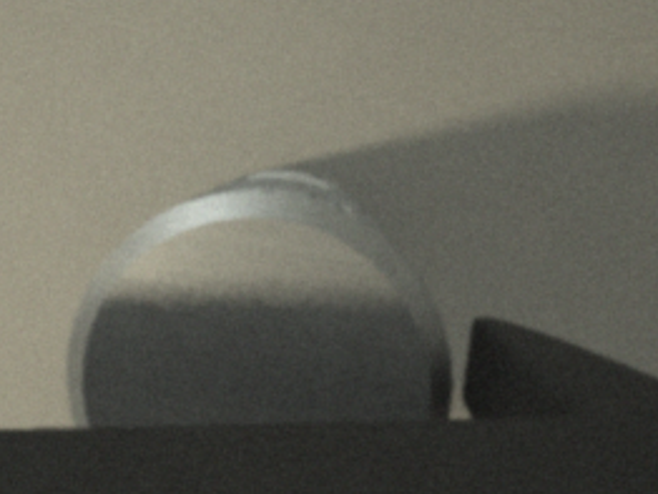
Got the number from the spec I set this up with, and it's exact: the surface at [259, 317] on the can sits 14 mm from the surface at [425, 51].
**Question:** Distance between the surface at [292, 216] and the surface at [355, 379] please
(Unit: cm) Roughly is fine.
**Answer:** 3 centimeters.

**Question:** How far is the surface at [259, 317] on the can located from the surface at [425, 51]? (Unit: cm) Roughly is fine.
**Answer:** I think there's been a mix-up: it looks like 14 centimeters, not 14 mm.

